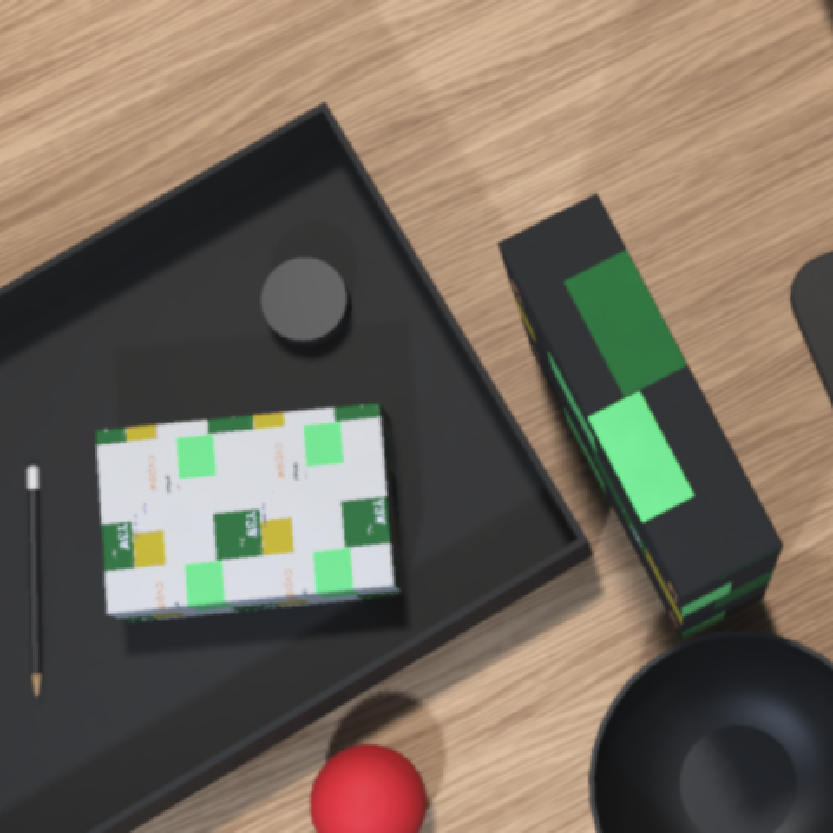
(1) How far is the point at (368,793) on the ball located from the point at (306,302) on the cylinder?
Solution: around 1 ft
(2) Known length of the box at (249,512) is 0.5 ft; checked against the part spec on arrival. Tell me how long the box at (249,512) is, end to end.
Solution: 0.5 ft
